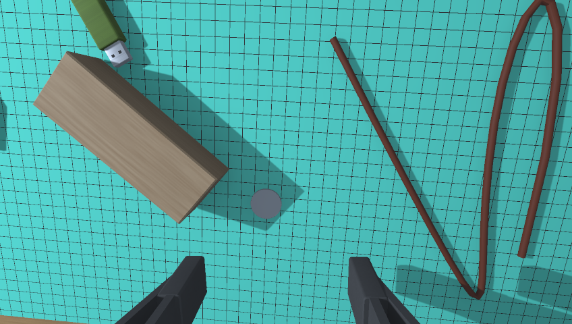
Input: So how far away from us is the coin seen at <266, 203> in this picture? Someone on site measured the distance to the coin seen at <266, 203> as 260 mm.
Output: 260 mm
